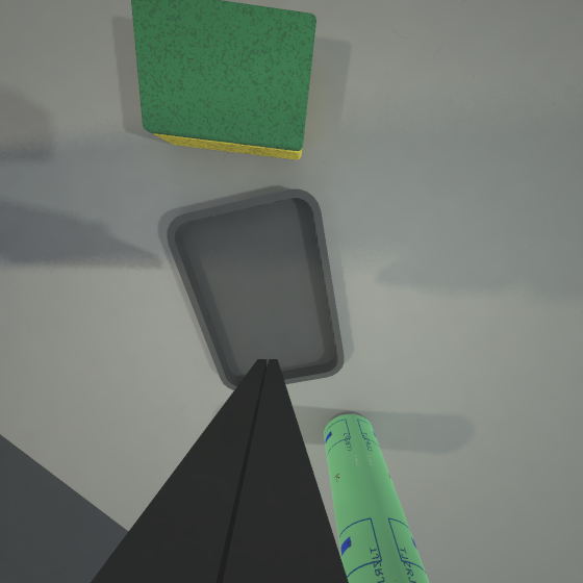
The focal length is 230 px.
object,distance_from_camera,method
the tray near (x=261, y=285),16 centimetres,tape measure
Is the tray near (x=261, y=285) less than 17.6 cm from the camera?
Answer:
yes
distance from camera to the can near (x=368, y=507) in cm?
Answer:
about 13.6 cm
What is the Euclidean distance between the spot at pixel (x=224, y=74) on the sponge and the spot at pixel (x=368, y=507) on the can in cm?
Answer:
about 23.5 cm
